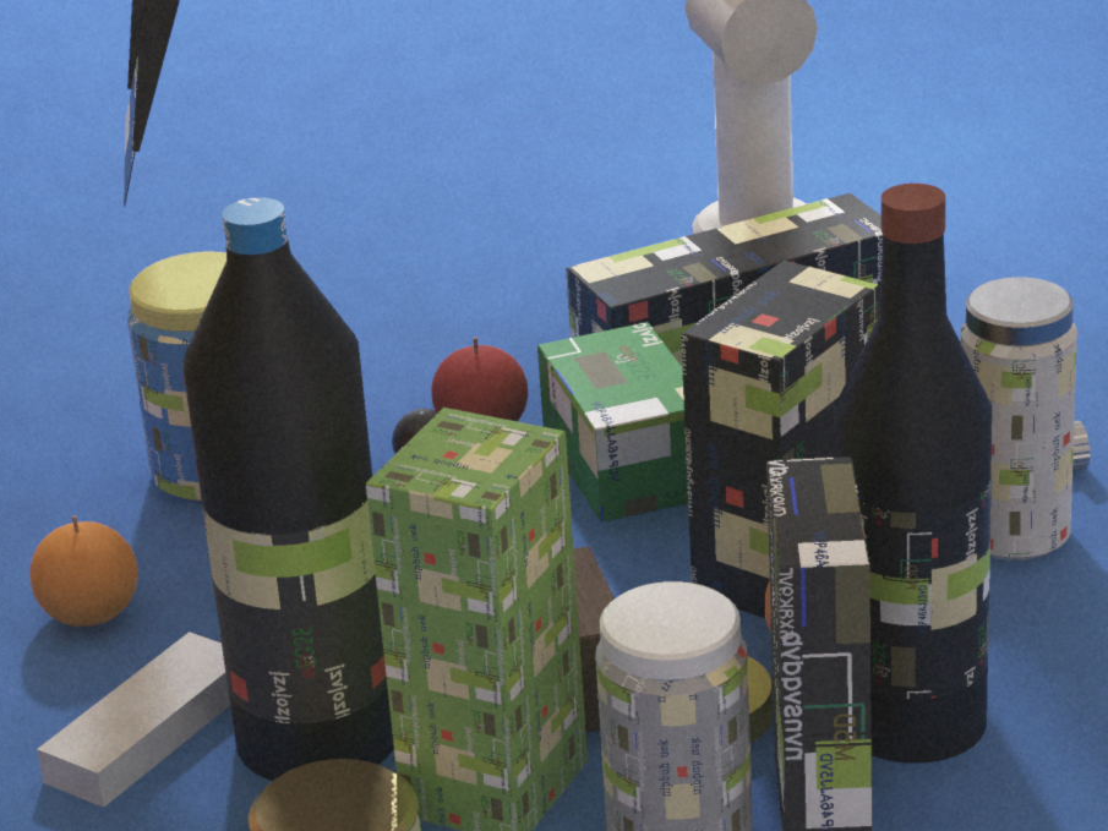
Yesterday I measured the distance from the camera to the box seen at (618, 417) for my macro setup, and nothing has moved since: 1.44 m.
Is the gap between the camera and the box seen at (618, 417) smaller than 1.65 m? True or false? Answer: True
